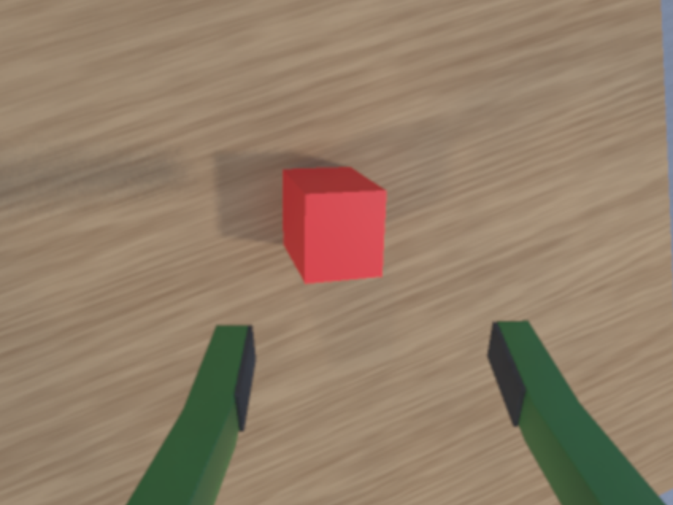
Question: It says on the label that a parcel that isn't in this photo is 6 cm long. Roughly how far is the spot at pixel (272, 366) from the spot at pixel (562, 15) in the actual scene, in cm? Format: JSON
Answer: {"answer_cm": 21.9}

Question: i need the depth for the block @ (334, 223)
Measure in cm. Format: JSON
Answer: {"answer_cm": 20.5}

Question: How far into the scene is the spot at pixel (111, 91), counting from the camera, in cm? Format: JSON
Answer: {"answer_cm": 21.2}

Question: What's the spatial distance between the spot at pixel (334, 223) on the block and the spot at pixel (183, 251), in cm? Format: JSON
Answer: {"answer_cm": 7.7}

